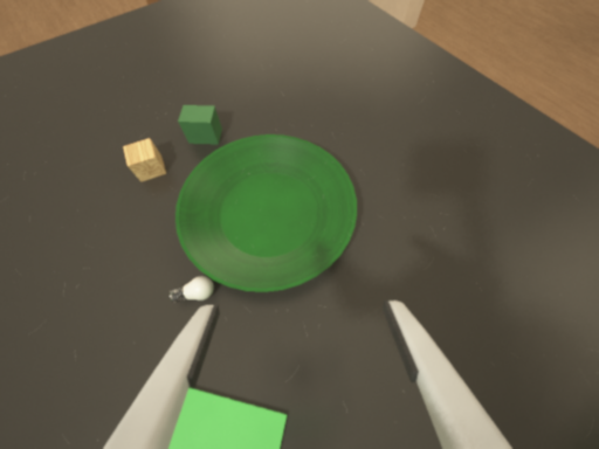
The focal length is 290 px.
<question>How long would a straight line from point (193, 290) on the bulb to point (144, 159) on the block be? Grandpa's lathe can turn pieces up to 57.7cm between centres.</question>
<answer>15cm</answer>
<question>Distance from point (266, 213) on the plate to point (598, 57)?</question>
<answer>243.4cm</answer>
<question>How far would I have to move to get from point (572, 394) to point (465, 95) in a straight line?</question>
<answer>33.5cm</answer>
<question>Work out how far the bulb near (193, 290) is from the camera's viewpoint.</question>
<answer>24.2cm</answer>
